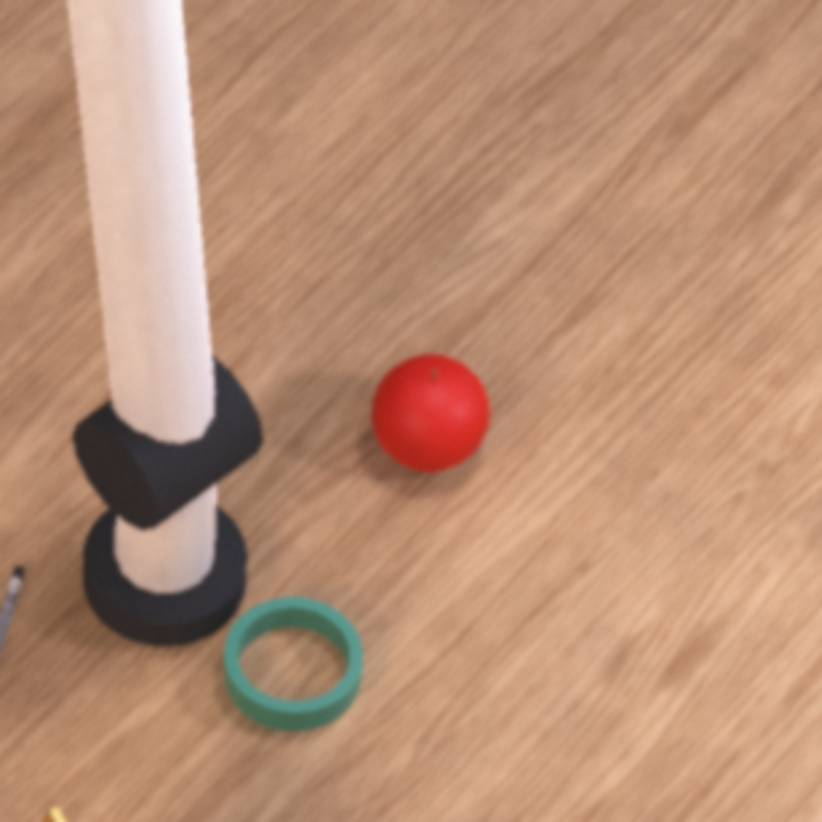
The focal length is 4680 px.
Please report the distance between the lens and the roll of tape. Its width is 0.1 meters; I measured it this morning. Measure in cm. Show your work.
True span = 10.0 cm (your figure)
Edges: (225, 664), (361, 664)
Span in the image = 361 - 225 = 136 px
Depth = focal length * true span / span in the image = 4680 * 10.0 / 136 = 344.1 cm
